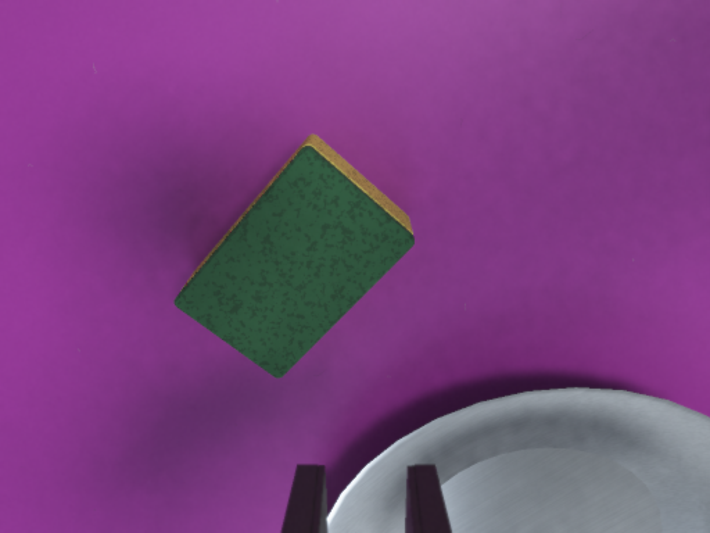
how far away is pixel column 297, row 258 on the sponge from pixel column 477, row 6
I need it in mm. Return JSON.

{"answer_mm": 117}

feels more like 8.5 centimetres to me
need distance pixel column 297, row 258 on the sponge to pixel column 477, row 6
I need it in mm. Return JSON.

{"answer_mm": 117}

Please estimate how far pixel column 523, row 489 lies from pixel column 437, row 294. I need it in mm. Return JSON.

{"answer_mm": 124}

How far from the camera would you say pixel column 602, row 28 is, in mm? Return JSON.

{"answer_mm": 210}

